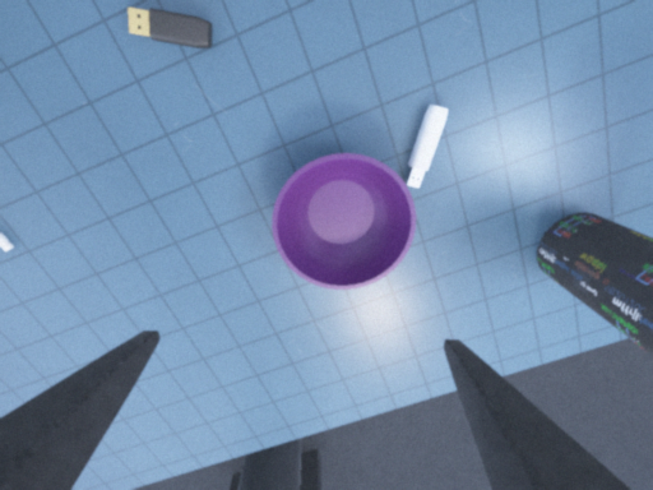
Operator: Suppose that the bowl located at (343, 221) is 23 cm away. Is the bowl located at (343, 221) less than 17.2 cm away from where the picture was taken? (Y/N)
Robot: N
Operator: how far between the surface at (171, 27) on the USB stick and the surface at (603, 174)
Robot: About 27.3 cm
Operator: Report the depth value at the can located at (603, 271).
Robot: About 18.7 cm
